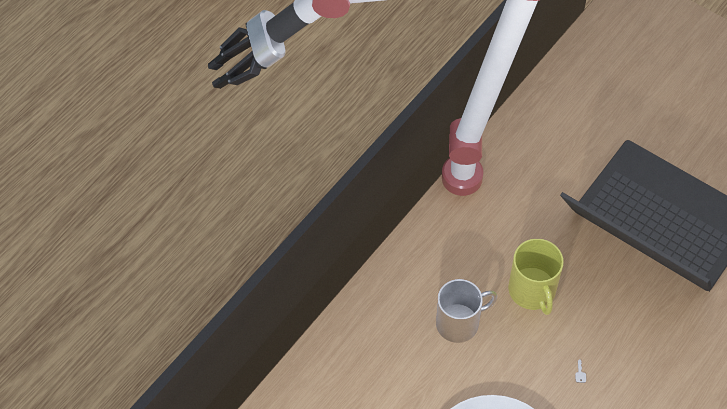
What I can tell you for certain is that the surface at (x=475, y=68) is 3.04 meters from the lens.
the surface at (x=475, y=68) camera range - 3.04 meters.
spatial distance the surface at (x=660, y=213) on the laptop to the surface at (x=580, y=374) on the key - 0.46 meters.
